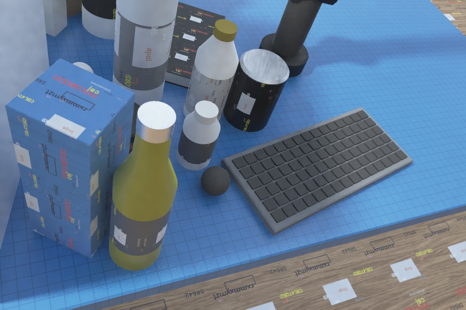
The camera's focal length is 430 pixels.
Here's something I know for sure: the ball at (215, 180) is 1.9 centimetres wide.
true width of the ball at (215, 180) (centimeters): 1.9
